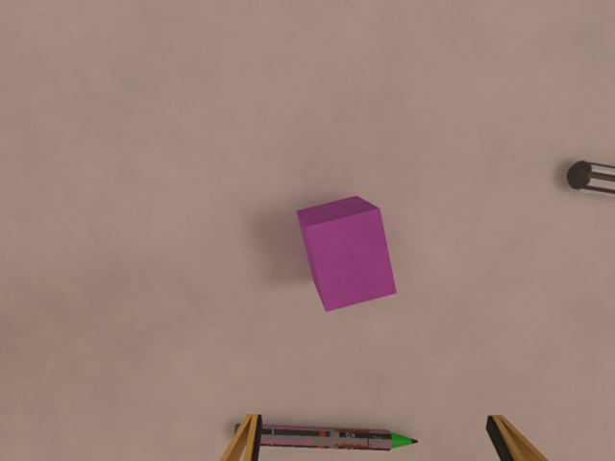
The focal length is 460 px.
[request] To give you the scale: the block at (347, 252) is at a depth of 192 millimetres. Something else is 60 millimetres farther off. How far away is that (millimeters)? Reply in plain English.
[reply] That would be 252 millimetres.
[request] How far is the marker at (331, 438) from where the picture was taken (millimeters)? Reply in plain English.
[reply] 247 millimetres.
